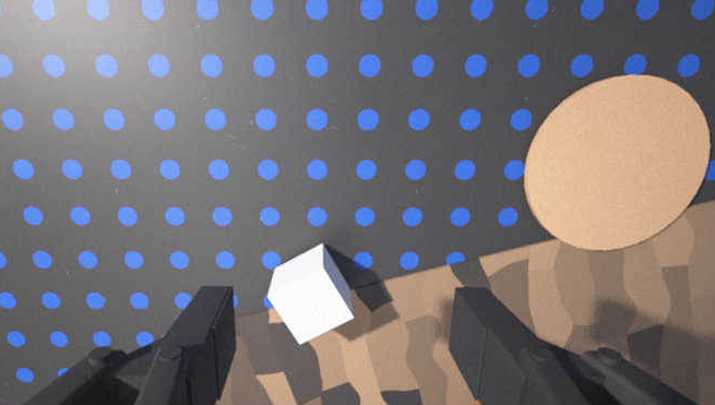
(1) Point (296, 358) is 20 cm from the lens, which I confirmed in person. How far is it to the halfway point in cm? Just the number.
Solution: 10
